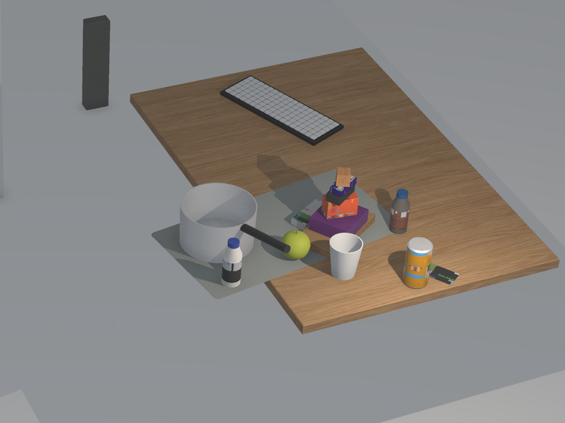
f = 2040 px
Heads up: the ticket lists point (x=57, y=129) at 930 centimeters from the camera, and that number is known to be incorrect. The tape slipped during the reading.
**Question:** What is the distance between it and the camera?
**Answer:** 701 centimeters

